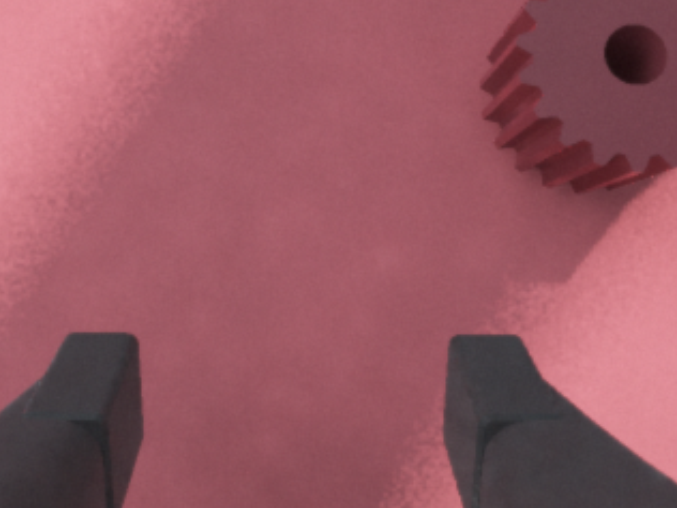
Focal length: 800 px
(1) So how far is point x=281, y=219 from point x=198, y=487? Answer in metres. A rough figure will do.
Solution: 0.04 meters
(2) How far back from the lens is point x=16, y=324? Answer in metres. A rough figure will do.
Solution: 0.11 meters
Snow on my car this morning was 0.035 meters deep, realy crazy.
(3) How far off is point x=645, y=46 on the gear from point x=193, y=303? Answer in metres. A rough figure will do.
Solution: 0.07 meters
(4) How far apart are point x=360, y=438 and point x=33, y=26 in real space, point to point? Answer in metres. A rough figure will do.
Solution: 0.07 meters
